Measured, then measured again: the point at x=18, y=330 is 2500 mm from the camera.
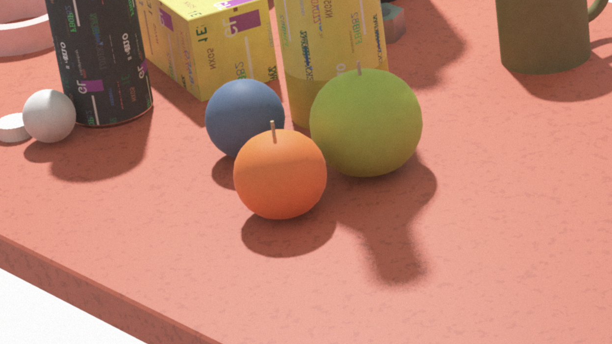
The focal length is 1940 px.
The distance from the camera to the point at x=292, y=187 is 1247 mm.
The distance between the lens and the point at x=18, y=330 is 2500 mm.
